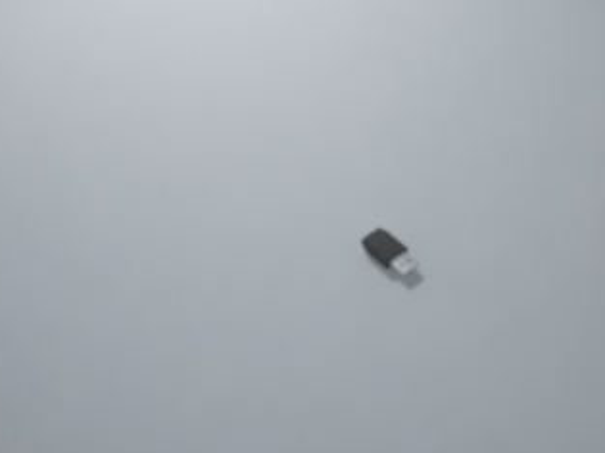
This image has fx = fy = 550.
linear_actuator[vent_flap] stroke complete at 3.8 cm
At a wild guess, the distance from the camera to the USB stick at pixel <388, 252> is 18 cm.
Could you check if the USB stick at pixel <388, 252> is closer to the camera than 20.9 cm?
no
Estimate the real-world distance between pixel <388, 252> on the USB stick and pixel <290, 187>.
9.1 cm
